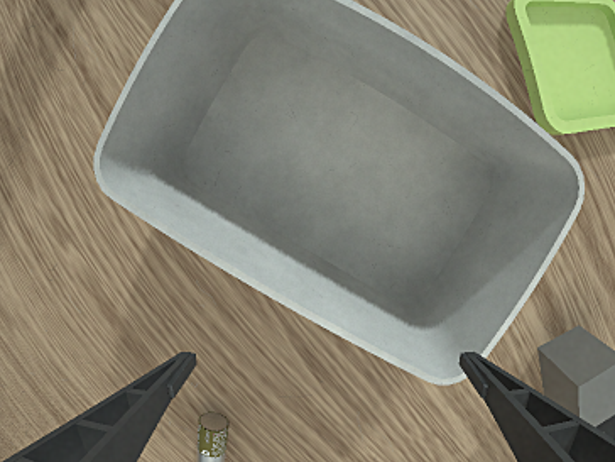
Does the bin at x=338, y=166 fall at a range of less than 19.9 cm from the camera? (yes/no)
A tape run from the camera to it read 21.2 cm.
No
